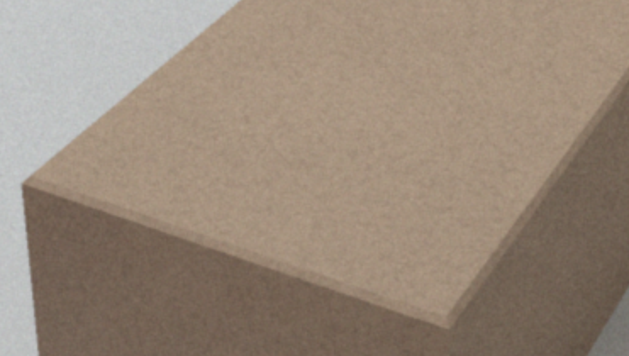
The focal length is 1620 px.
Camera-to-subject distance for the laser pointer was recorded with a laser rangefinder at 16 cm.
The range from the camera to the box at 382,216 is 18 cm.
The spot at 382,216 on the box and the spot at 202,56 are 4 cm apart.
